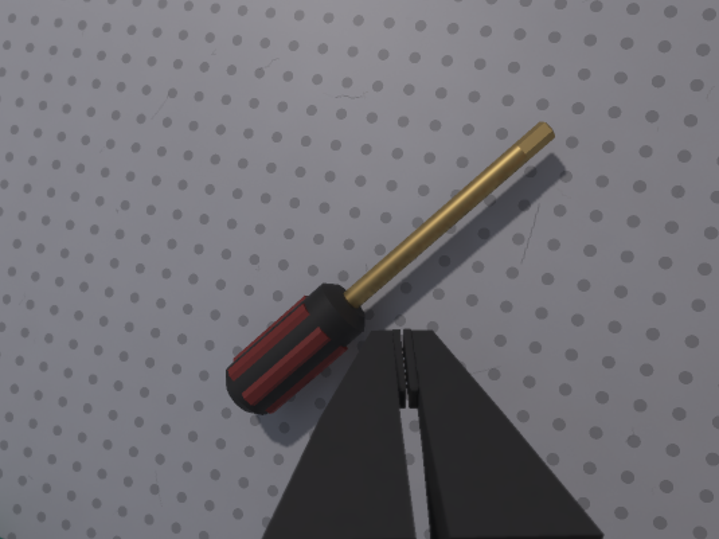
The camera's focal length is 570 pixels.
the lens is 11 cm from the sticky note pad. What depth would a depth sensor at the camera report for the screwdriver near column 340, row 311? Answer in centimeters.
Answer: Its depth is about 16.2 cm.
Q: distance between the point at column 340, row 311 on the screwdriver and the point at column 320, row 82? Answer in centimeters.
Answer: Approximately 7.7 cm.
